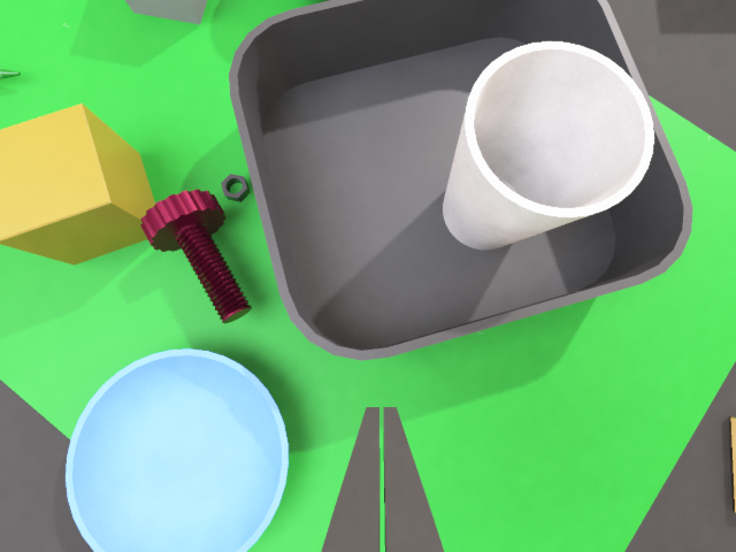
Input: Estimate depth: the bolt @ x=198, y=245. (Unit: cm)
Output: 19.9 centimetres
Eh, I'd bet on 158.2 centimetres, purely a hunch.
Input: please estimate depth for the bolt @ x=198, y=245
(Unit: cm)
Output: 19.9 centimetres
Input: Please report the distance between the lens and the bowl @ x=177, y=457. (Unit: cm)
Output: 20.3 centimetres
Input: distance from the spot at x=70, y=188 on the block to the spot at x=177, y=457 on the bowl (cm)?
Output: 13.5 centimetres
